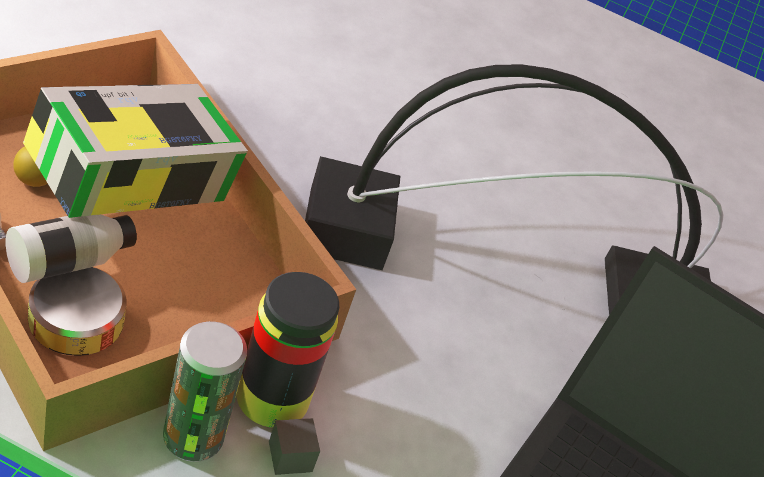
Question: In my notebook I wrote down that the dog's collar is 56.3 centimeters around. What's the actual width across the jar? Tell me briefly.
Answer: Something like 6.5 centimeters.

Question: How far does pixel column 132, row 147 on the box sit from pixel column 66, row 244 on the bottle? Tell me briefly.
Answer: Roughly 10.3 centimeters.

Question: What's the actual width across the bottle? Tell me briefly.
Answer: About 4.9 centimeters across.

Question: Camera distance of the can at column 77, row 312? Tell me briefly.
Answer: 101 centimeters from the camera.

